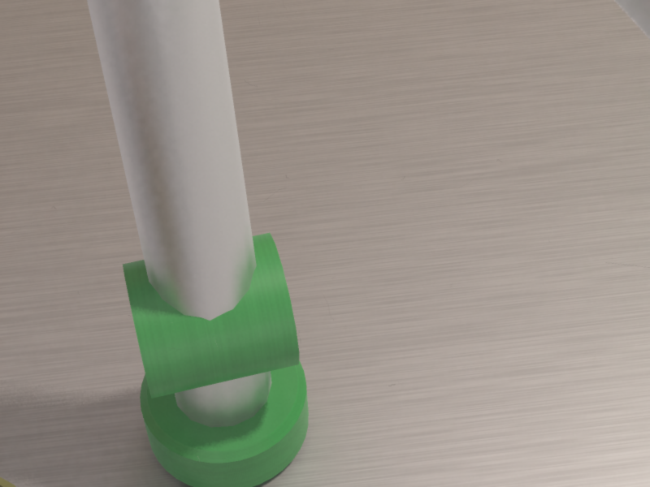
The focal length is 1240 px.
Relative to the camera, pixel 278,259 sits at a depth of 54 centimetres.
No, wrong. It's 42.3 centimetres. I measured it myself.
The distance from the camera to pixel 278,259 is 42.3 centimetres.
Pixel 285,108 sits 61 centimetres from the camera.
